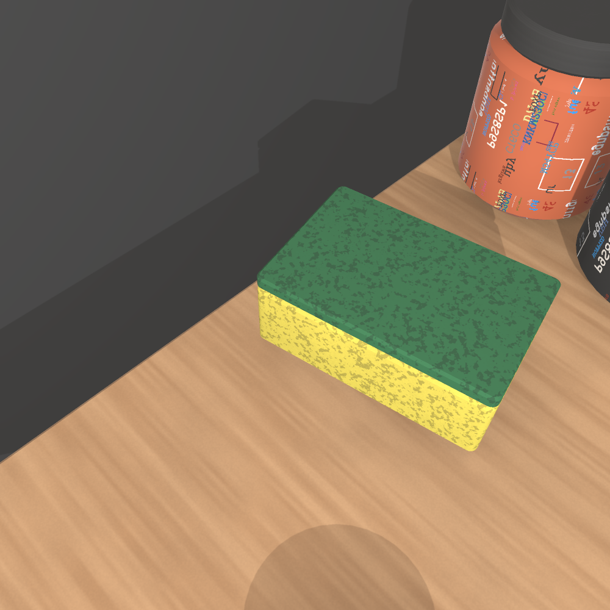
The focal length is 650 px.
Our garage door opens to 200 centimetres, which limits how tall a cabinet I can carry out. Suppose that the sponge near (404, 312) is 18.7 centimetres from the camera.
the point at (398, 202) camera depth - 26.3 centimetres
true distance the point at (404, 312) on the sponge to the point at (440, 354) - 1.7 centimetres
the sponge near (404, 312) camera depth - 18.7 centimetres
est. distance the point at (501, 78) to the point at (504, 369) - 10.9 centimetres
